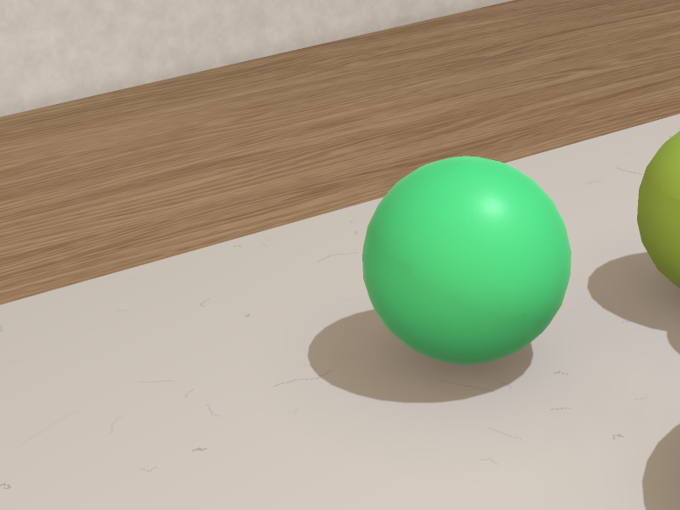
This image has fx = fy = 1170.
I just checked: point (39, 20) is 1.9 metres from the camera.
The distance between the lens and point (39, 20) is 1.9 metres.
